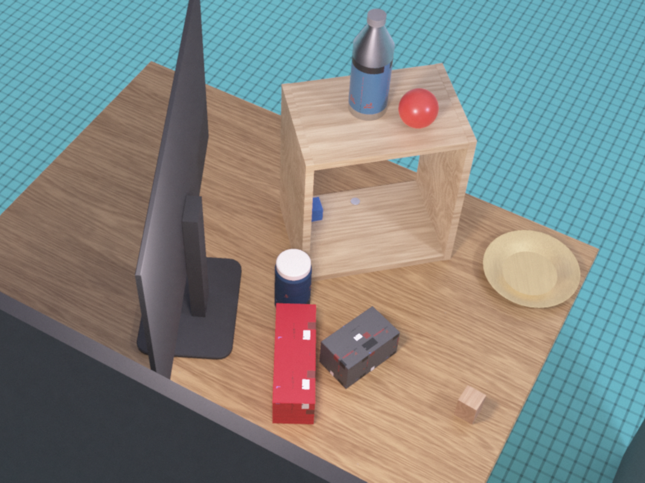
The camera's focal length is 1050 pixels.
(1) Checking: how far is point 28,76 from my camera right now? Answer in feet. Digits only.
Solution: 10.5
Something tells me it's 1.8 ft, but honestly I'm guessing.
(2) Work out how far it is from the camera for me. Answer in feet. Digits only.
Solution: 10.5
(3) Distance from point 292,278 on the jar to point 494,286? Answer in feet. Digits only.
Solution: 1.3
